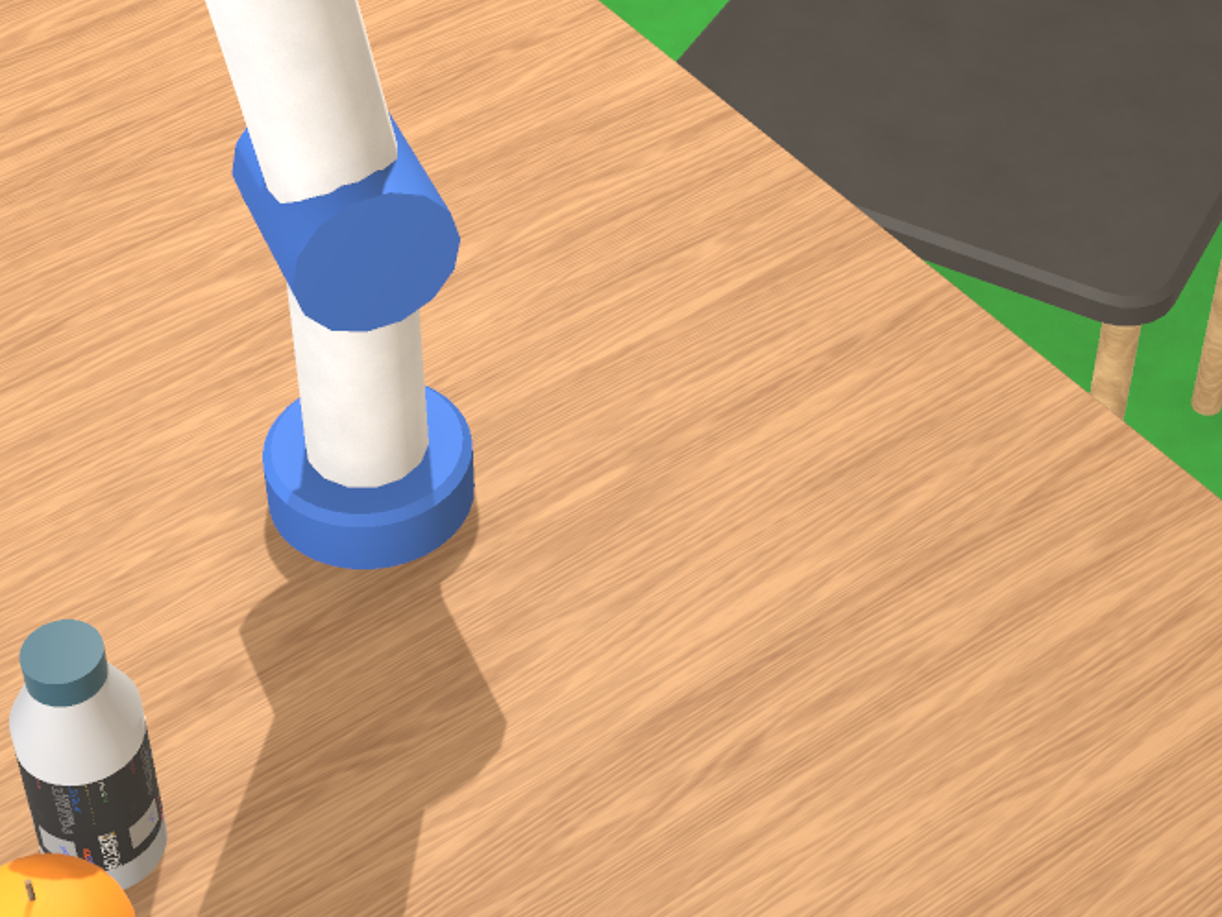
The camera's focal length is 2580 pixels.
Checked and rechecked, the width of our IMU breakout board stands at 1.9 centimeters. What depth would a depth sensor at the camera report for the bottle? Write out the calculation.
Real size ≈ 4.7 cm
Edges: (19, 769), (148, 743)
Apparent size = √((148 - 19)² + (769 - 743)²) = 132 px
Distance = focal length × real size / apparent size = 2580 × 4.7 / 132 = 91.9 cm
